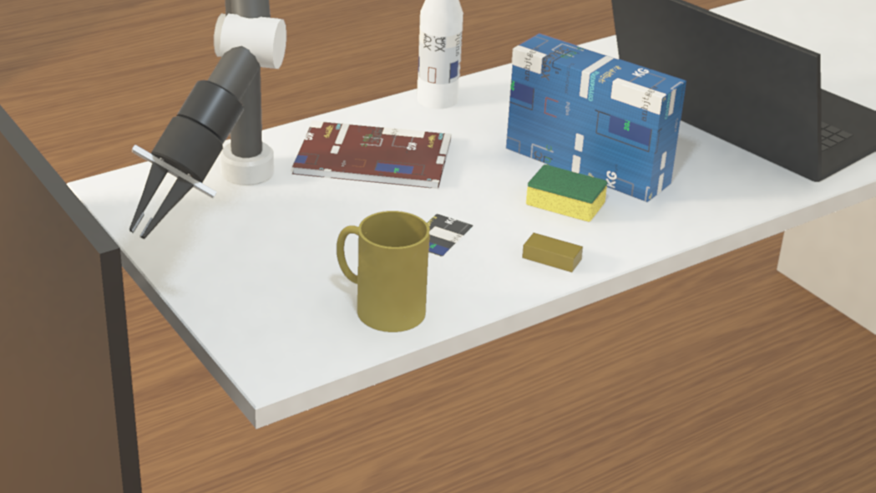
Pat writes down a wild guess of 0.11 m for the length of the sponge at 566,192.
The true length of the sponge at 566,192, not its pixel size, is 0.1 m.
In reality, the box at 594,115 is 0.16 m wide.
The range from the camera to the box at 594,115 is 1.83 m.
